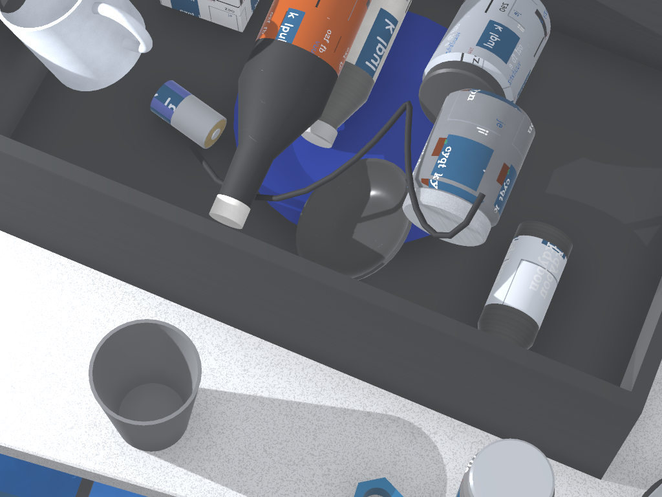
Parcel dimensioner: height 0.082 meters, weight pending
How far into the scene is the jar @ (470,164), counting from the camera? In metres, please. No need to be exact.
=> 1.4 meters
